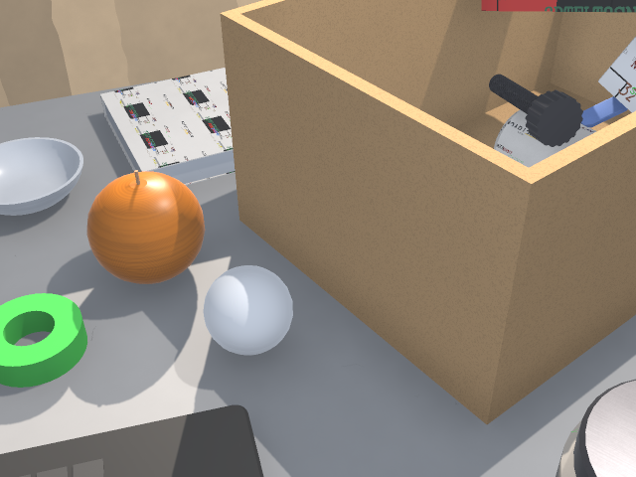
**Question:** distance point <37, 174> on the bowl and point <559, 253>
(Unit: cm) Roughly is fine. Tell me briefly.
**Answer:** About 45cm, straight-line.

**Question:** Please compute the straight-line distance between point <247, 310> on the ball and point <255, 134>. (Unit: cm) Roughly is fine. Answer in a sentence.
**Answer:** It's about 14cm.

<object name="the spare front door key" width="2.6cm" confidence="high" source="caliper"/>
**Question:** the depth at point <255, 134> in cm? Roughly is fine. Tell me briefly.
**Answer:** Looks like 54cm.

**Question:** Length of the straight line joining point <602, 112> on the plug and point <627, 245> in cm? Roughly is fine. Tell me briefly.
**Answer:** Somewhere around 19cm.

